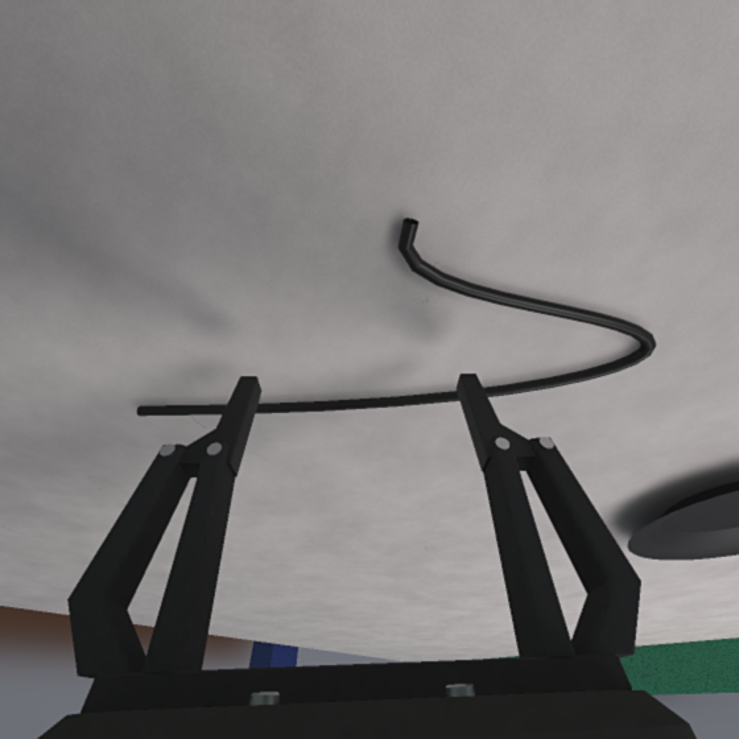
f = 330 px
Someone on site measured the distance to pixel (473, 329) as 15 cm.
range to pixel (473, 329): 15 cm
